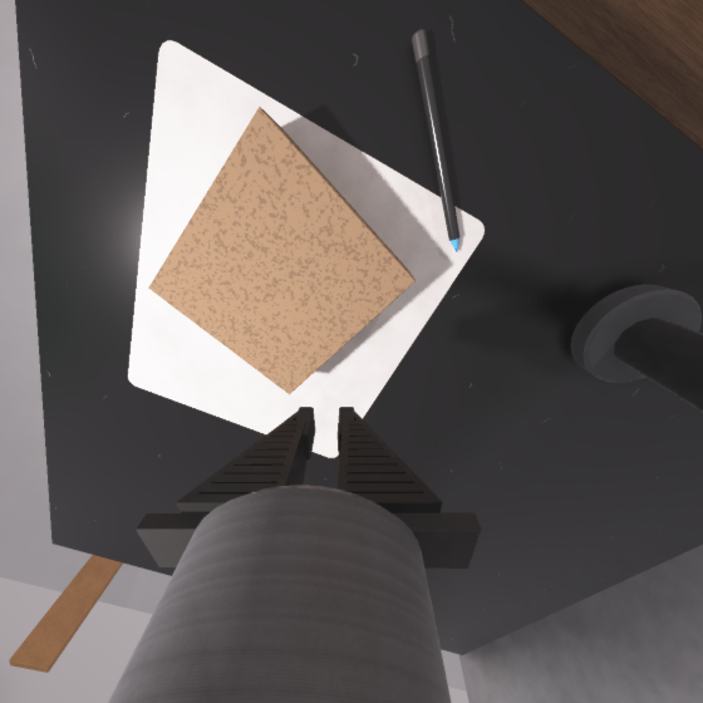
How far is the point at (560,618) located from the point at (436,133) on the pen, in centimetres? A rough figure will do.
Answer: 80
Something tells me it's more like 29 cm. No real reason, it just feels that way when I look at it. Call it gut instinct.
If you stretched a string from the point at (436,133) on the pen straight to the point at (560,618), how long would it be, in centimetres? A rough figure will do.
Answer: 80
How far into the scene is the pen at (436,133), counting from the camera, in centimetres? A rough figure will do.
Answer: 18
